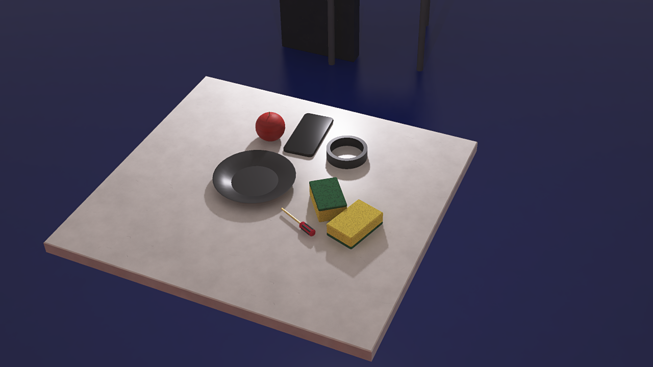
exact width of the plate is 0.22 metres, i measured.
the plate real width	0.22 metres
